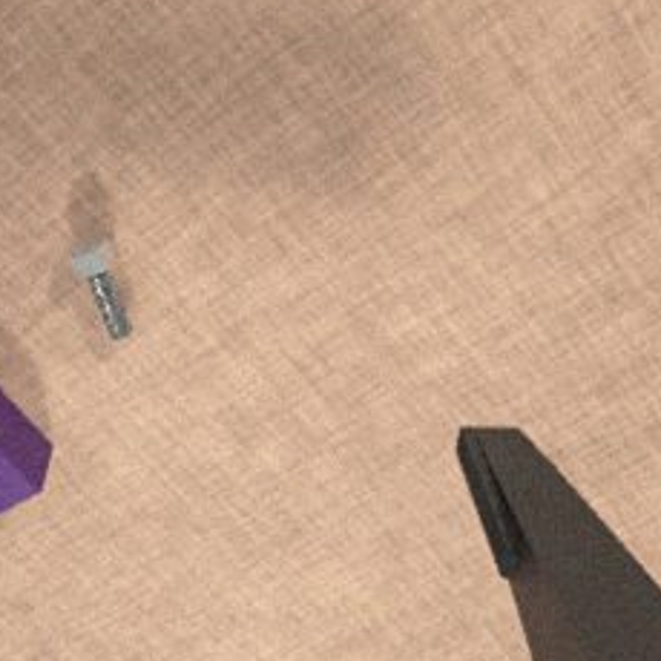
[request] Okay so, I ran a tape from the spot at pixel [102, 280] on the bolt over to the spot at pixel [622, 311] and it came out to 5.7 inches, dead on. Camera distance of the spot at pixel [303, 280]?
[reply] In camera coordinates, the spot at pixel [303, 280] has a depth of 9.5 inches.
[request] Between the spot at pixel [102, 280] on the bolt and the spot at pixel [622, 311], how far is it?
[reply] Going straight from the spot at pixel [102, 280] on the bolt to the spot at pixel [622, 311] covers 5.7 inches.
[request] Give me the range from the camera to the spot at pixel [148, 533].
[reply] In camera coordinates, the spot at pixel [148, 533] has a depth of 11.3 inches.
